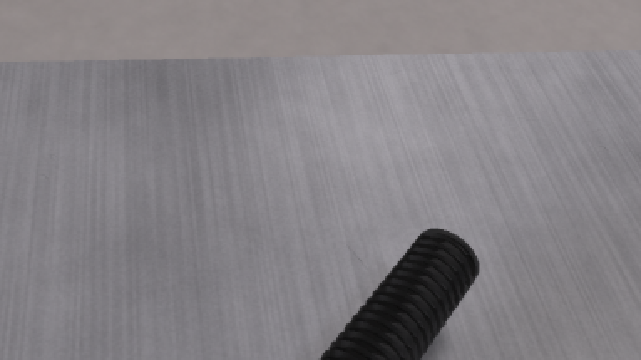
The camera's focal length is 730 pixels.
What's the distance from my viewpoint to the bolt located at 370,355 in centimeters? ~13.8 centimetres.
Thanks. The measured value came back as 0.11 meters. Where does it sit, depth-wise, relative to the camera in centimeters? 11 centimetres.
